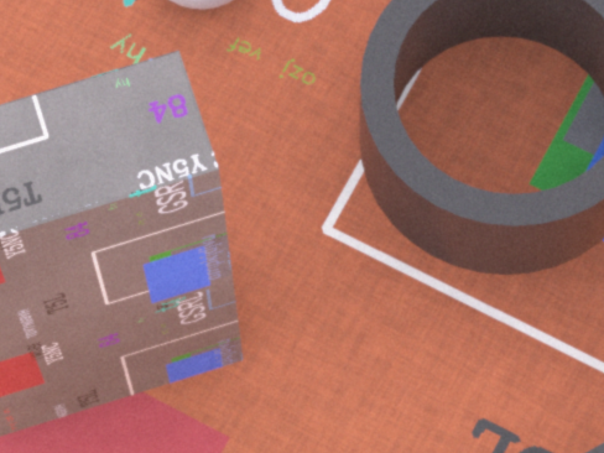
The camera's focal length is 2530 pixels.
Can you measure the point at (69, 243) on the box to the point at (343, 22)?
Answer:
219mm.
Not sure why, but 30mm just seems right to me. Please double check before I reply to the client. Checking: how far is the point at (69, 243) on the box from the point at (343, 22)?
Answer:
219mm.
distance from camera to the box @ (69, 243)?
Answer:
686mm.
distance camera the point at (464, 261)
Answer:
839mm.
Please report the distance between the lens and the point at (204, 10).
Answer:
879mm.
